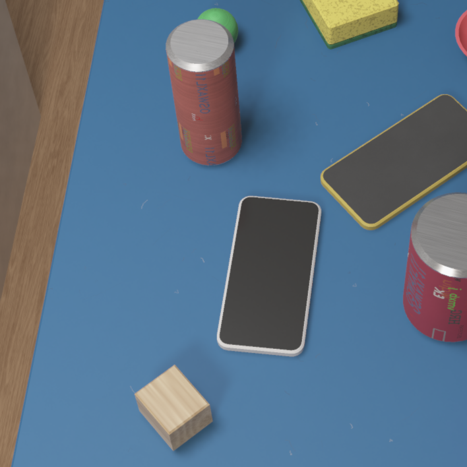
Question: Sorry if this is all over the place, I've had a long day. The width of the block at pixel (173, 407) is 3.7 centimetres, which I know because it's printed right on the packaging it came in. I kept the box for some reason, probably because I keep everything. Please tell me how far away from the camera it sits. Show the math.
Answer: Actual size ≈ 3.7 cm, as given
Opposite edges: (151, 424), (196, 390)
Size in the image = √((196 - 151)² + (424 - 390)²) = 56 px
Focal length ≈ 1260 px
Depth = focal length · actual size / size in the image = 1260 · 3.7 / 56 = 83.2 cm
